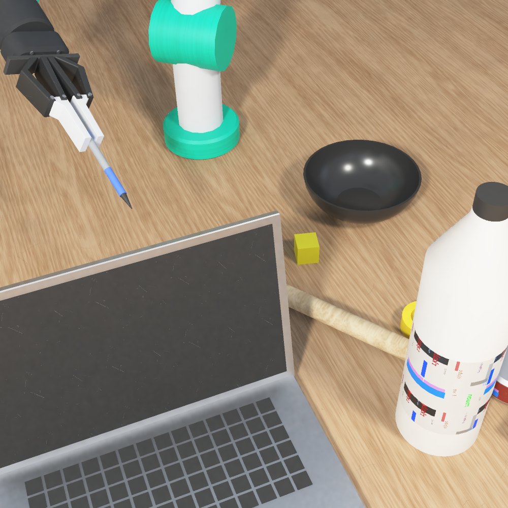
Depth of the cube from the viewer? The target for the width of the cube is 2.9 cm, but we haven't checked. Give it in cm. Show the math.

True span ≈ 3.2 cm
Opposite edges: (294, 249), (319, 247)
Span in the image = √((319 - 294)² + (249 - 247)²) = 25 px
Focal length ≈ 750 px
Distance = focal length · true span / span in the image = 750 · 3.2 / 25 = 96.0 cm
